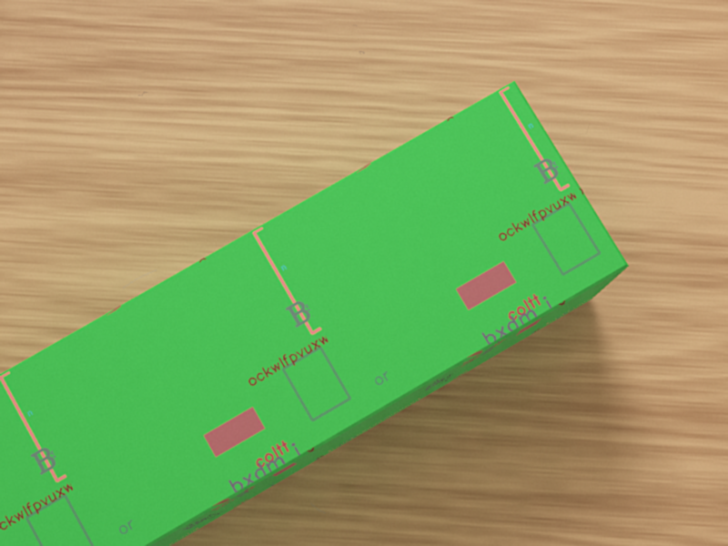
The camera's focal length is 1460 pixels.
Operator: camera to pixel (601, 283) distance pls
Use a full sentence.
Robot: The depth at pixel (601, 283) is 425 mm.
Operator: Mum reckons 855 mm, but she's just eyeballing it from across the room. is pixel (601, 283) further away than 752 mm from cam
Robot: No.
